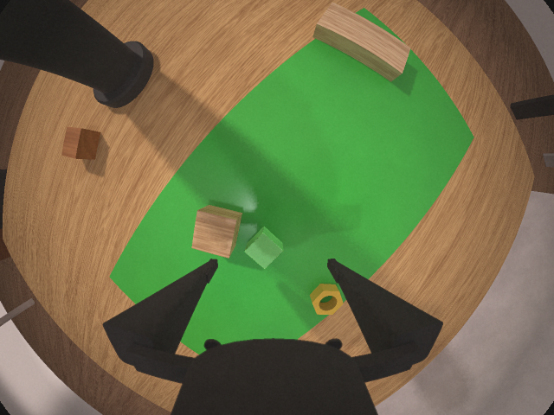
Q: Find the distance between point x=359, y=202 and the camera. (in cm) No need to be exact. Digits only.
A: 21
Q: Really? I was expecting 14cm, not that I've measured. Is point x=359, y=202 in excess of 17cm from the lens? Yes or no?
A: yes
